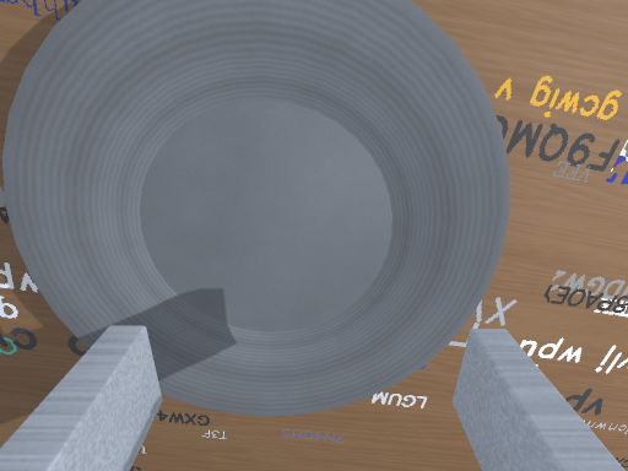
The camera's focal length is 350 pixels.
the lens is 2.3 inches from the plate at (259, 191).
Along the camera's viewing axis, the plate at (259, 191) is 2.3 inches out.
